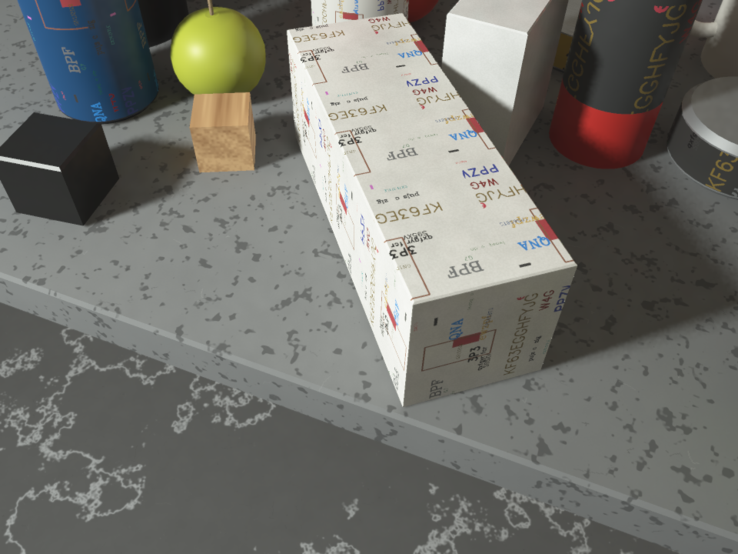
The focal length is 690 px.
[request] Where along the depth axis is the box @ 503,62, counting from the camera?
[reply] approximately 35.5 cm
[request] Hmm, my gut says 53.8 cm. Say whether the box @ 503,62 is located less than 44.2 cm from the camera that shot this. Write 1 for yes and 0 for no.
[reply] 1
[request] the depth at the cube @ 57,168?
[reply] approximately 35.4 cm
